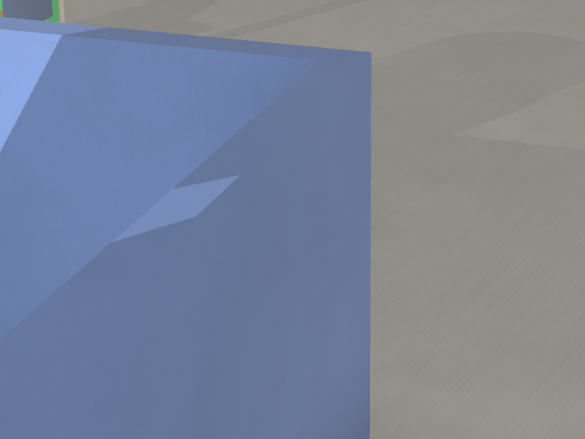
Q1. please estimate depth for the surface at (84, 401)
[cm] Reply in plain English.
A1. About 30.2 centimeters.

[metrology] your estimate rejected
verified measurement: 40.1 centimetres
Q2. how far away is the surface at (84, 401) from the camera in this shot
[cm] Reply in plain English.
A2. 40.1 centimeters, as you mentioned.

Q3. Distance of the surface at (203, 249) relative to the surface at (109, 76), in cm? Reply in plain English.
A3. Straight line: 16.3 centimeters.

